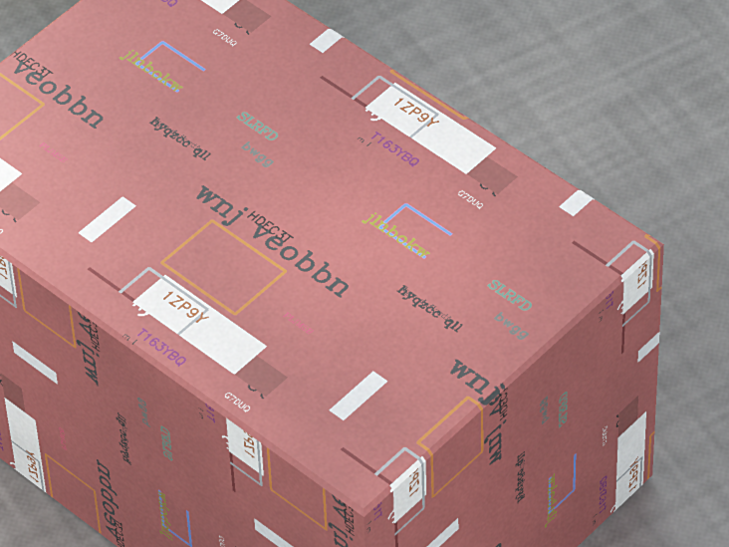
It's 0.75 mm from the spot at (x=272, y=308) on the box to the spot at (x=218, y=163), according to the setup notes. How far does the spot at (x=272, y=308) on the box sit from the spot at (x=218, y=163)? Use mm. Roughly 34 mm. The 0.75 mm figure must have the wrong number or unit.
